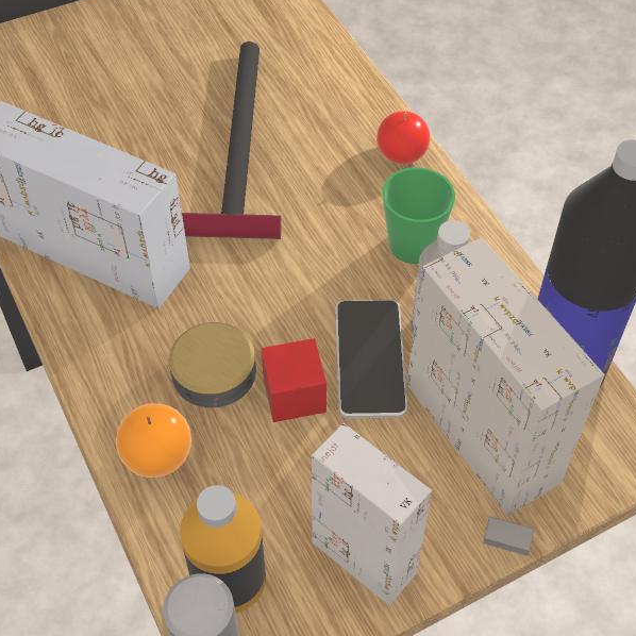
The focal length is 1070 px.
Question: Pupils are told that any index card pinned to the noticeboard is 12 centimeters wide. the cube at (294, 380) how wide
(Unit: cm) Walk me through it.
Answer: Depth ≈ 101.9 cm
Edge pixels: (264, 385), (323, 374)
Apparent size = √((323 − 264)² + (385 − 374)²) = 60 px
Physical size = depth × apparent size / focal length = 101.9 × 60 / 1070 = 5.7 cm
